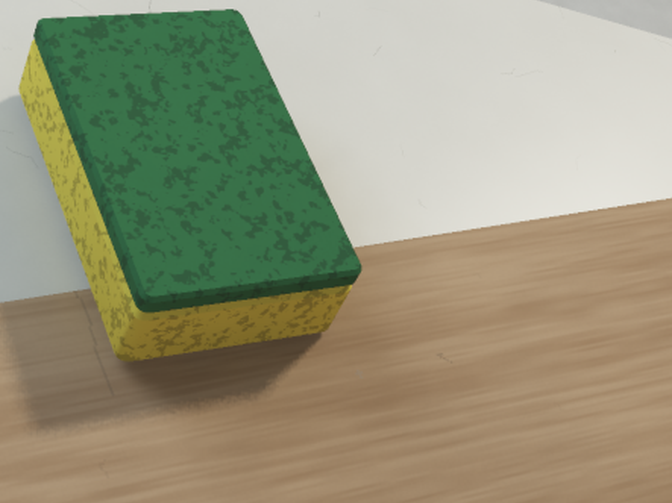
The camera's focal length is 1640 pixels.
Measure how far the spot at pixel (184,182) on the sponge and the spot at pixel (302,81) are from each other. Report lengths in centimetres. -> 8.7cm.
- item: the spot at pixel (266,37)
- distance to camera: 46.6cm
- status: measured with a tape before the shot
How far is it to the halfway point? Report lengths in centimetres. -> 23.3cm.
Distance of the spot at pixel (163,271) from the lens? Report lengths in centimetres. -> 36.5cm.
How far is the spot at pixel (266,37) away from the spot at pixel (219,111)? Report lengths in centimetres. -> 7cm.
